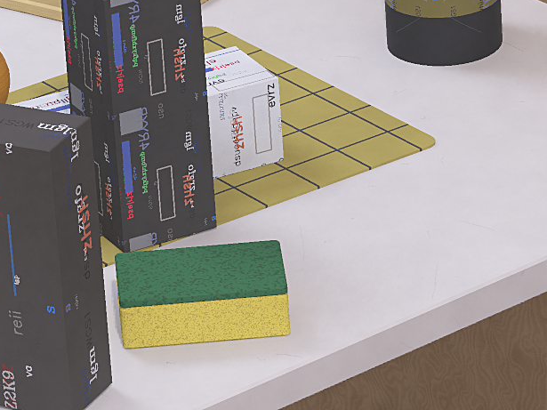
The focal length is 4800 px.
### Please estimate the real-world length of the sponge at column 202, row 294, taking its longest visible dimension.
about 0.11 meters

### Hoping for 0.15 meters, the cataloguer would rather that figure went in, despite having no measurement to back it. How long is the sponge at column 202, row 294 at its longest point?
about 0.11 meters

